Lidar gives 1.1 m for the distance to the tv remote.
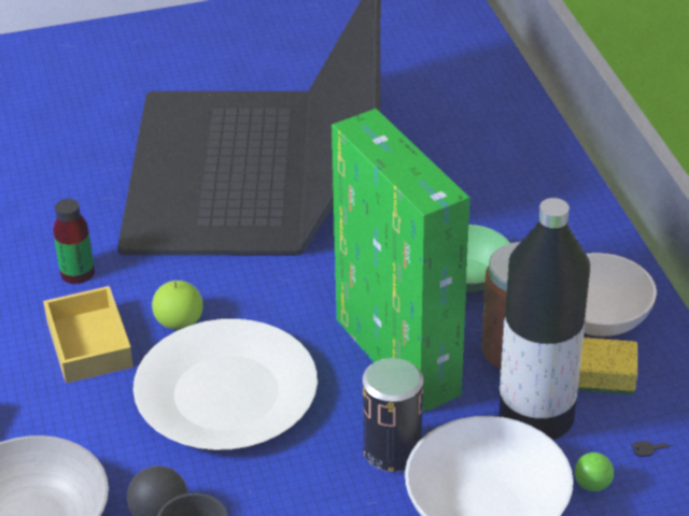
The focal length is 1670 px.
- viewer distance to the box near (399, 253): 1.84 m
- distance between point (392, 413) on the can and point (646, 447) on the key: 0.31 m
